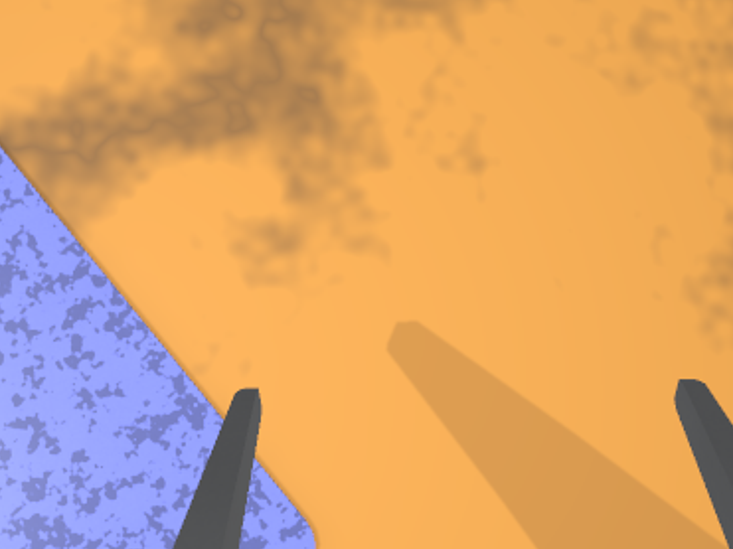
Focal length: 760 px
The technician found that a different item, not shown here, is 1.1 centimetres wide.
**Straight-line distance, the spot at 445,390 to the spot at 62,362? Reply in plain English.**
The direct distance between the spot at 445,390 and the spot at 62,362 works out to 8 centimetres.

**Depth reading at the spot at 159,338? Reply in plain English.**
In camera coordinates, the spot at 159,338 has a depth of 17 centimetres.

